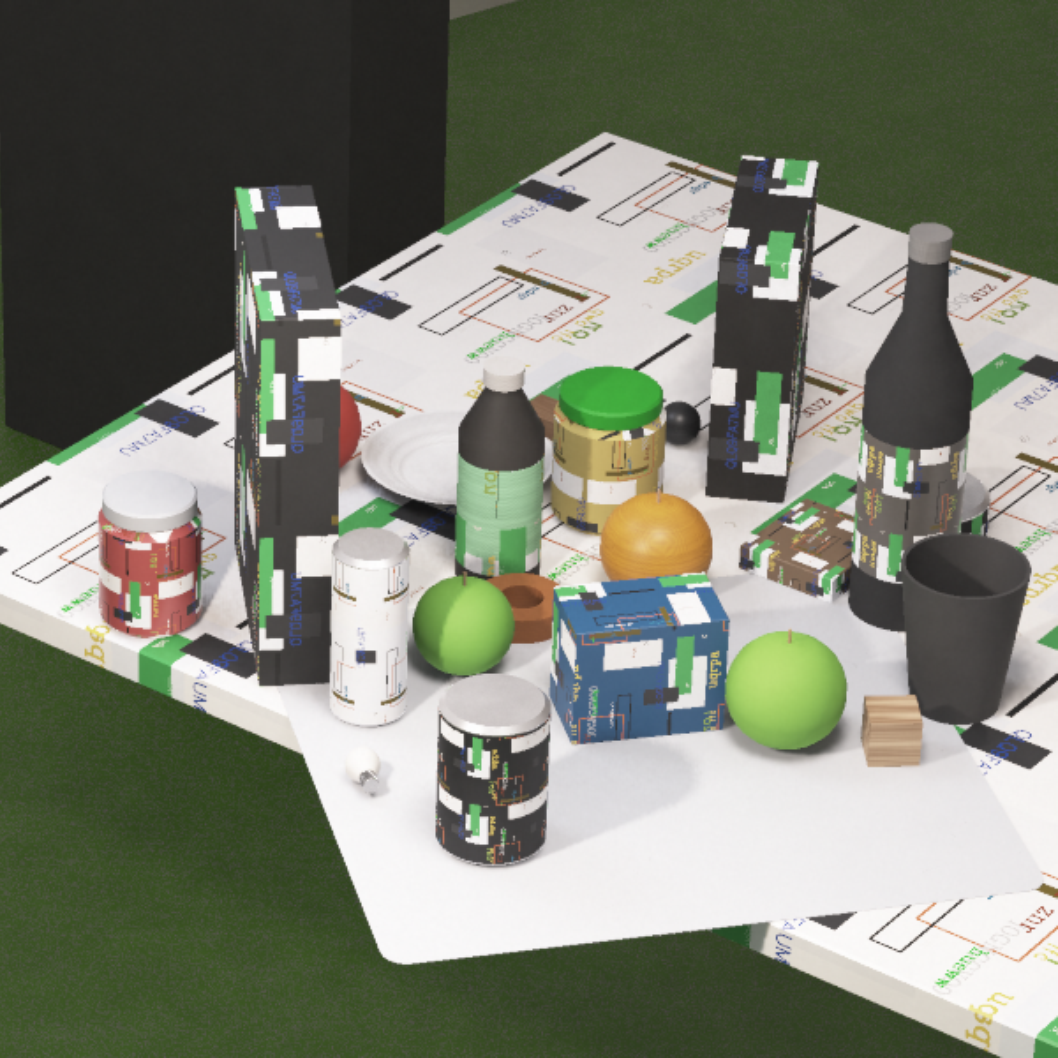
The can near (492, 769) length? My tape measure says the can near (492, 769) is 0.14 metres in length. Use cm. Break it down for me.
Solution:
Real size ≈ 14.0 cm (from the question)
No estimate is needed, so the answer is 14.0 cm.
